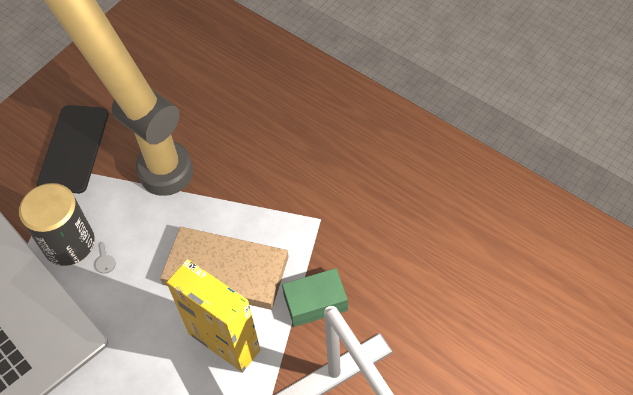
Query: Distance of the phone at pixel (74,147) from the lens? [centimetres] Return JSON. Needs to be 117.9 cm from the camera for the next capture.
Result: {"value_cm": 132.1}
